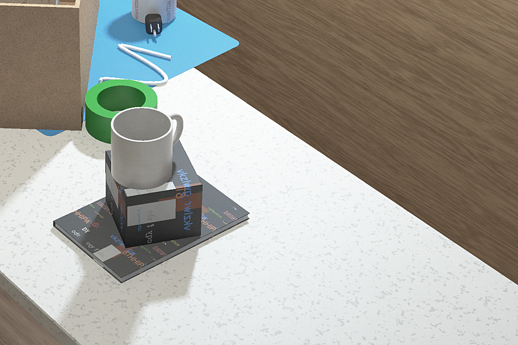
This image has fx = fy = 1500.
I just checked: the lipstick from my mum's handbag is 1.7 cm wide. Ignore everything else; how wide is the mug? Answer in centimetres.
8 cm

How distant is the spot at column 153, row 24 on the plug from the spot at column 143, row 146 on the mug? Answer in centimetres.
59 cm

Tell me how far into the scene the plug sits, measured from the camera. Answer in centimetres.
256 cm

